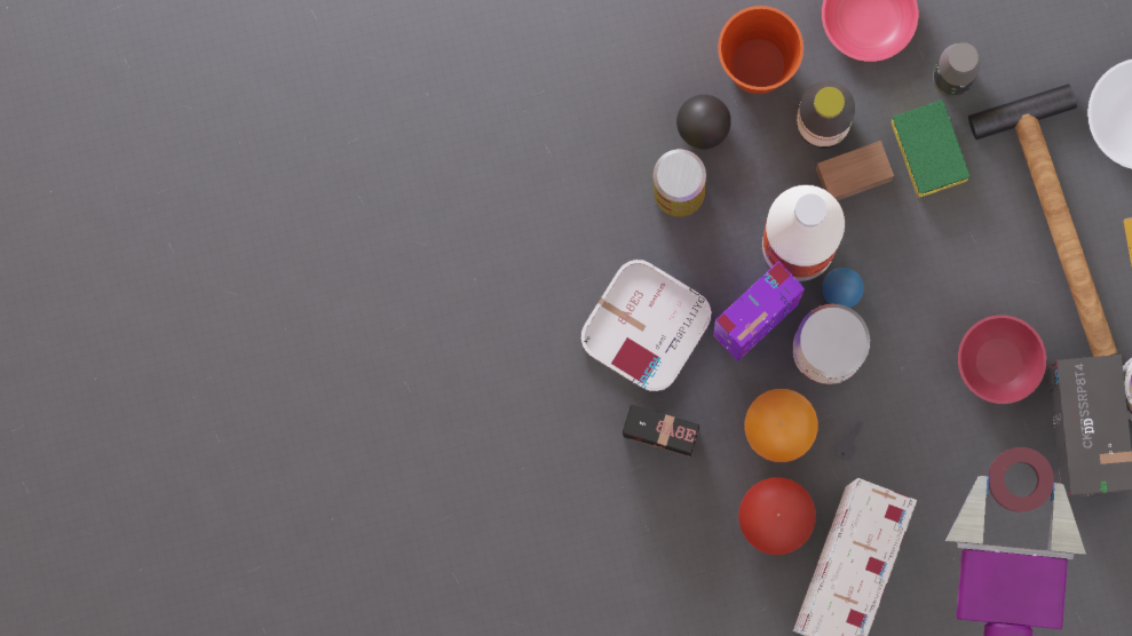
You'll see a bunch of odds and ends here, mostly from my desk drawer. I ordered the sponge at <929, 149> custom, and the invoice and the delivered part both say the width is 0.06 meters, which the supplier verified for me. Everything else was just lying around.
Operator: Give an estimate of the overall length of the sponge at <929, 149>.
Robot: Approx. 0.09 meters
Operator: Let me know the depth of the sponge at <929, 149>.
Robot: Approx. 3.37 meters
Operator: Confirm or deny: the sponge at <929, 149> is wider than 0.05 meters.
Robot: Yep
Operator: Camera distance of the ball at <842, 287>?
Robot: Approx. 3.34 meters
